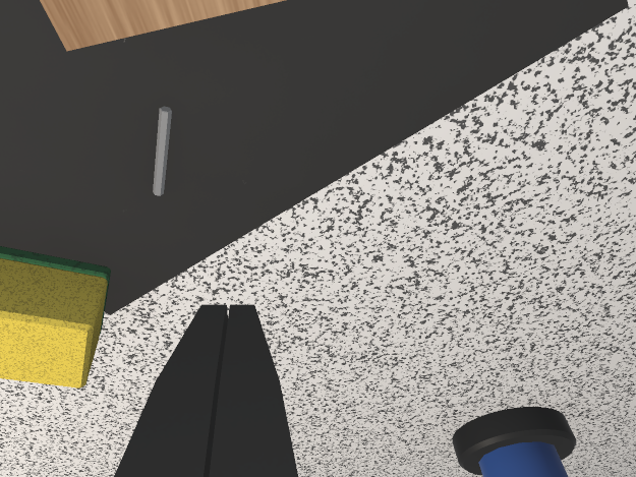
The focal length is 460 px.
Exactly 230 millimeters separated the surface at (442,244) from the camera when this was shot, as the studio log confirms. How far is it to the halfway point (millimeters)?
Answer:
115 millimeters
